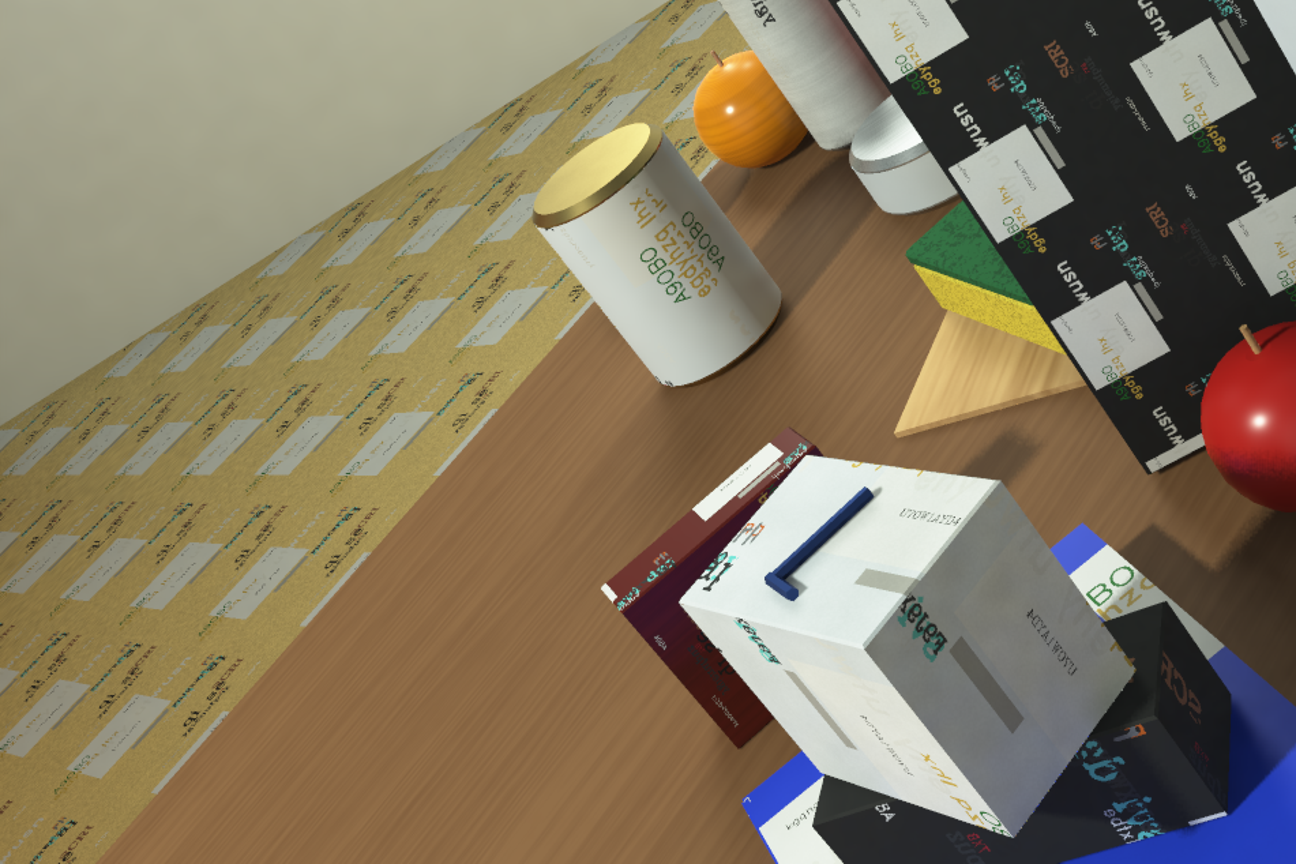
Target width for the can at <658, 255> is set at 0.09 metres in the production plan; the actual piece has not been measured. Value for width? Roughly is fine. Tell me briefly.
The width across the can at <658, 255> works out to 0.07 metres.
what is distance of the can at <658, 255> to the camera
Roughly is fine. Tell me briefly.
The can at <658, 255> sits 0.96 metres from the camera.
